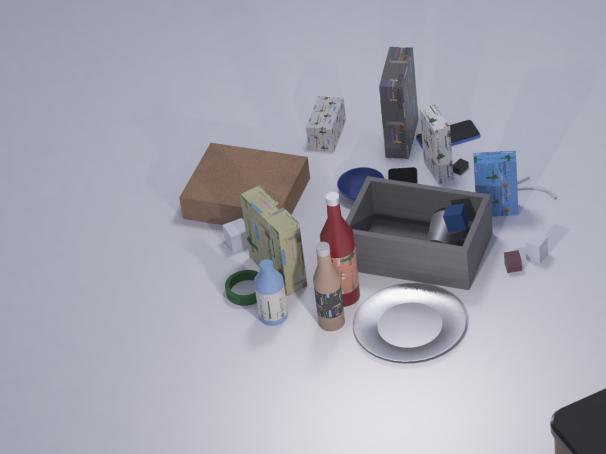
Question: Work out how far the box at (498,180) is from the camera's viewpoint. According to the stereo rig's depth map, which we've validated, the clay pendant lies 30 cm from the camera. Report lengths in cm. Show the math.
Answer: Physical size ≈ 9.6 cm
Edge pixels: (475, 185), (516, 182)
Size in pixels = √((516 − 475)² + (185 − 182)²) = 41 px
Focal length ≈ 2220 px
Distance from the camera = focal length × physical size ÷ size in pixels = 2220 × 9.6 ÷ 41 = 519.8 cm
